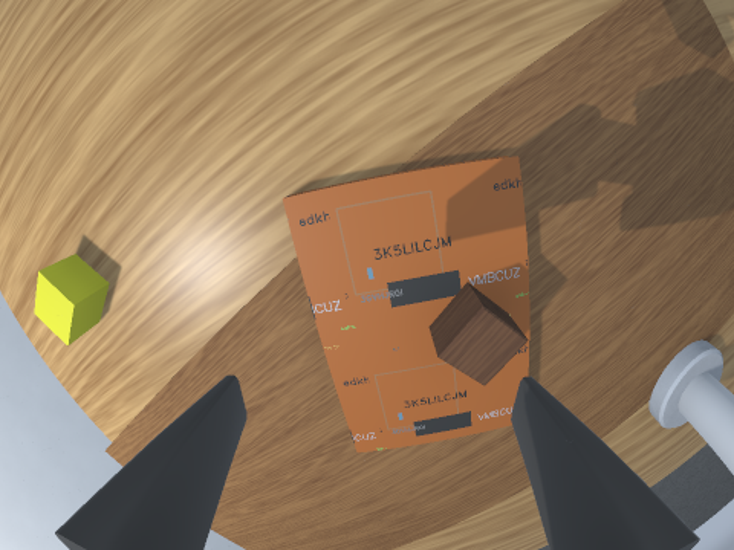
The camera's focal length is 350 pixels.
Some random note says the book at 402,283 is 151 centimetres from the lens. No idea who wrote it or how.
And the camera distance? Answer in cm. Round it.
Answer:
18 centimetres.
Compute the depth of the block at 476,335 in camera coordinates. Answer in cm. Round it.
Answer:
16 centimetres.
